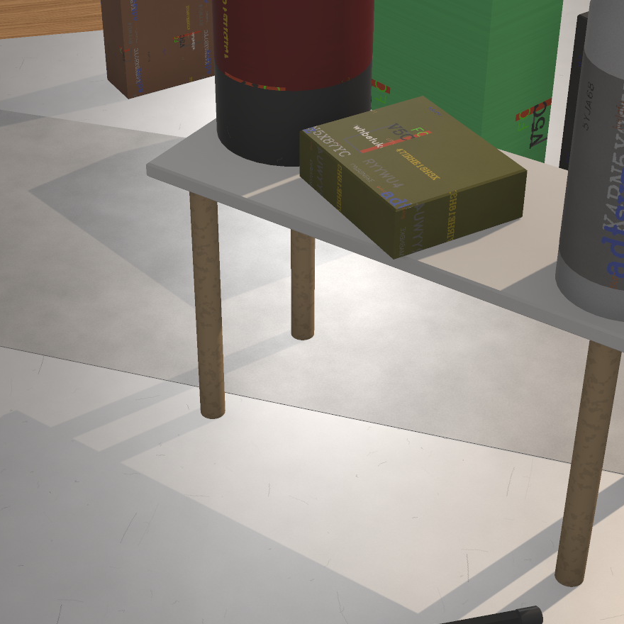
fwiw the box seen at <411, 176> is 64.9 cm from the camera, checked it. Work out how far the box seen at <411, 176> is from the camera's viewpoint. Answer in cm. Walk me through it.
Distance from the camera ~ 64.9 cm (from the question)
So the depth is 64.9 cm.
